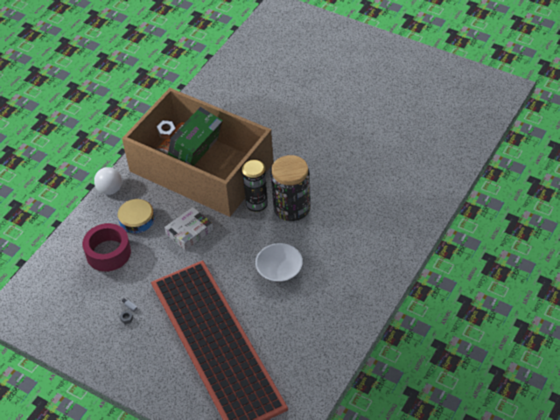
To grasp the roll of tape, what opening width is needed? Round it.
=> 0.1 m
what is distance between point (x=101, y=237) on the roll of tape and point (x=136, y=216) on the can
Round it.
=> 0.1 m
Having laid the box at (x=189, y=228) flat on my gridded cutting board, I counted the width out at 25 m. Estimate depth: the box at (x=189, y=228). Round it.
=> 2.5 m
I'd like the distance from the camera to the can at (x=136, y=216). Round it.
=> 2.5 m
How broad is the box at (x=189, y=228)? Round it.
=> I think there's been a mix-up: it looks like 0.1 m, not 25 m.
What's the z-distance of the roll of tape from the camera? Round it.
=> 2.5 m
